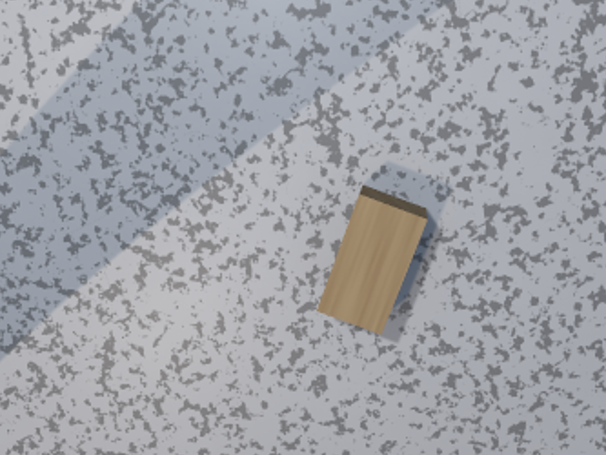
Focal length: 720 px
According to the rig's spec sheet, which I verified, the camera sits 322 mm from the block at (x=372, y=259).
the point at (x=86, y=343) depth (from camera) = 380 mm
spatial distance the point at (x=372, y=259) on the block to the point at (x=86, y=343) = 161 mm
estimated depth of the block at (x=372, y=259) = 322 mm
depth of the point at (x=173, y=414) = 382 mm
